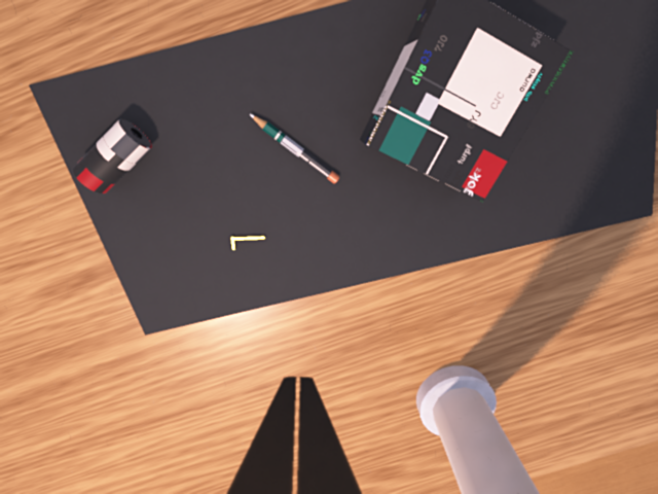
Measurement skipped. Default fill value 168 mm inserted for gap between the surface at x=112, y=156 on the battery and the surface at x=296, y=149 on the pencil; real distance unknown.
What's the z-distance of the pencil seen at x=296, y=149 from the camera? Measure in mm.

374

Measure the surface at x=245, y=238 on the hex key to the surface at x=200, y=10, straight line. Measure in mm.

201

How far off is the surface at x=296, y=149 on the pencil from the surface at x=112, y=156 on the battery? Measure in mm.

157

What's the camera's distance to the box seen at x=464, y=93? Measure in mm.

326

